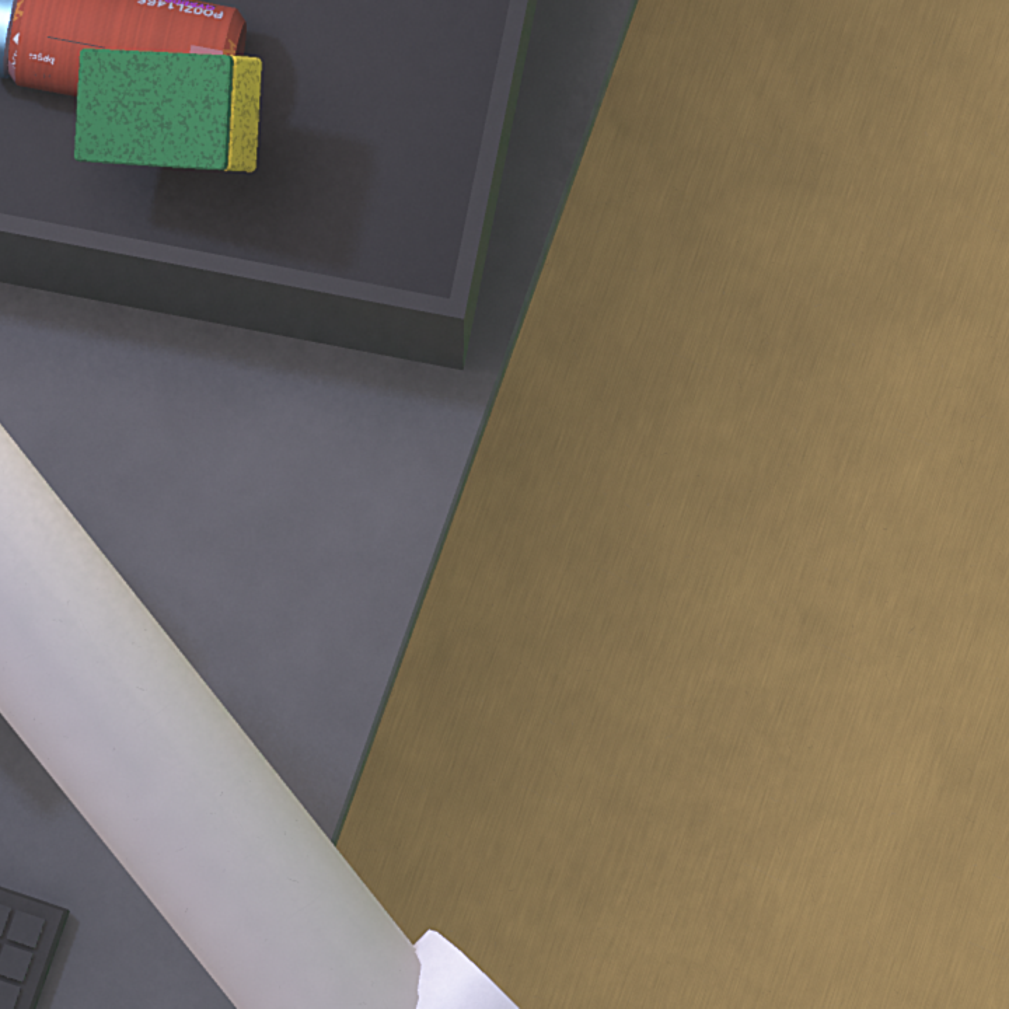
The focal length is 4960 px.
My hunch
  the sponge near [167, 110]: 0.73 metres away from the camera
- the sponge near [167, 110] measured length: 0.1 metres
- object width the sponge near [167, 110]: 0.06 metres
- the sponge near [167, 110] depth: 2.62 metres
